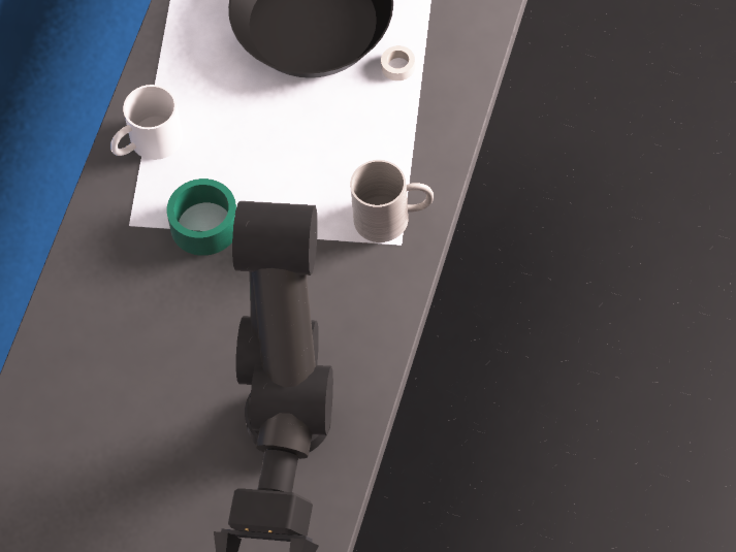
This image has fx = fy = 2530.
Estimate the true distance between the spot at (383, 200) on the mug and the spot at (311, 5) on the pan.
0.36 meters

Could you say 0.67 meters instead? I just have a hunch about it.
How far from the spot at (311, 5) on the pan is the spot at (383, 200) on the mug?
0.36 meters

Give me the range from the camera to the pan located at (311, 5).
3.71 meters

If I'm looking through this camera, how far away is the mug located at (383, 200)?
3.53 meters

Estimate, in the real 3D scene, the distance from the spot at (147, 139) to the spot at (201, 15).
0.26 meters

